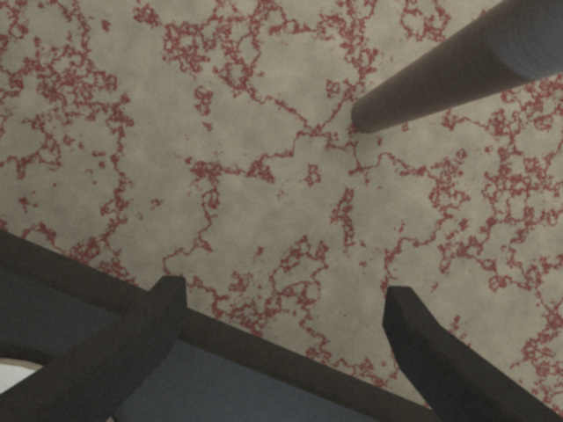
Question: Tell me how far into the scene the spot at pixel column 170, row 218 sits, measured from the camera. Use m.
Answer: 0.84

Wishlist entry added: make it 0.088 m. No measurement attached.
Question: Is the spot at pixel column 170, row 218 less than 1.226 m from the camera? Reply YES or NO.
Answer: YES.

